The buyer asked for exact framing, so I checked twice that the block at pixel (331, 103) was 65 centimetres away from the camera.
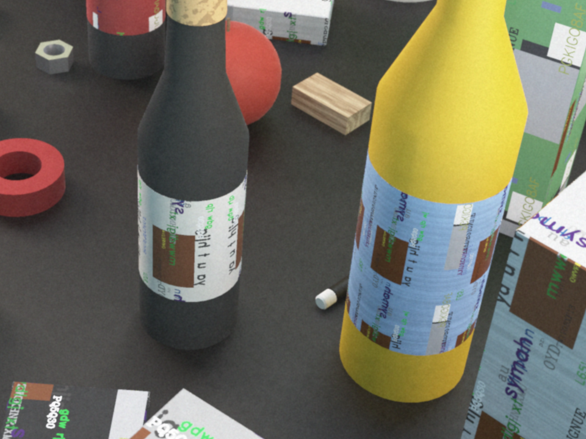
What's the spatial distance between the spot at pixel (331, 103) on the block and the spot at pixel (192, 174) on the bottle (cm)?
21.2 centimetres
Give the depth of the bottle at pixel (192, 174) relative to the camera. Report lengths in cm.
It's 45.3 centimetres away.
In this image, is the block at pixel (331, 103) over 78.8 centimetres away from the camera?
No
